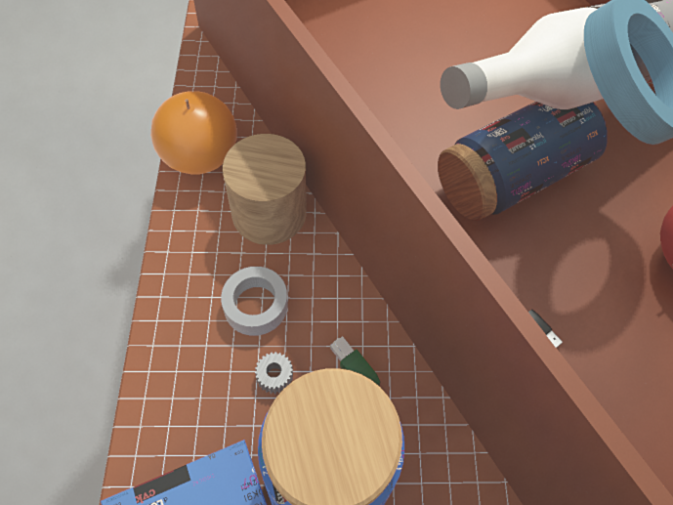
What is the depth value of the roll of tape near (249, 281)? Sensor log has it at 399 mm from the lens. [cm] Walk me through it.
Distance from the camera ≈ 39.9 cm, as given
So the depth is 39.9 cm.
